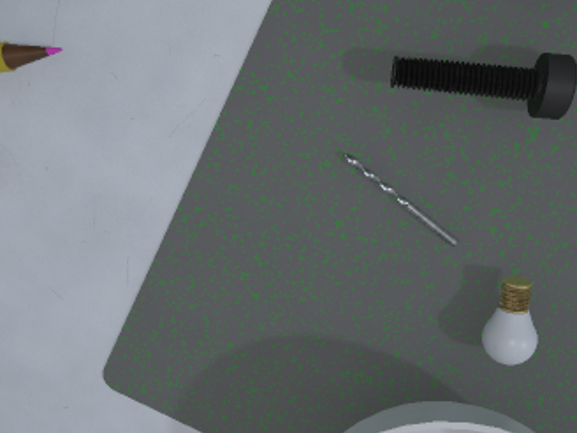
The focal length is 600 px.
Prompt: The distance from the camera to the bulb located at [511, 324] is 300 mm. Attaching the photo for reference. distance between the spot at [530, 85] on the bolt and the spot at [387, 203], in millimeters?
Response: It comes to 89 mm.

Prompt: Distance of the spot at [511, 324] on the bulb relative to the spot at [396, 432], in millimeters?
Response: 83 mm

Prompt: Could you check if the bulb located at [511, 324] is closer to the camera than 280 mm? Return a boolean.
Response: False

